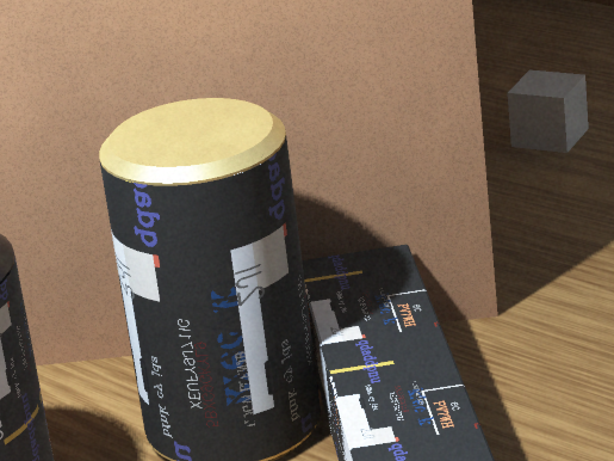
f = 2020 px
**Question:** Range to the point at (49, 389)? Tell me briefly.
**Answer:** It's about 80 centimetres away.

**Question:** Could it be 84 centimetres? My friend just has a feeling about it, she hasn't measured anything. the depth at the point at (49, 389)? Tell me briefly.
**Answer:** 80 centimetres or so.

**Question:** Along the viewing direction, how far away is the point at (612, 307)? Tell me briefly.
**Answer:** 81.1 centimetres, roughly.

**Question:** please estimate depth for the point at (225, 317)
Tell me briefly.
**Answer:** Depth: 70.2 centimetres.

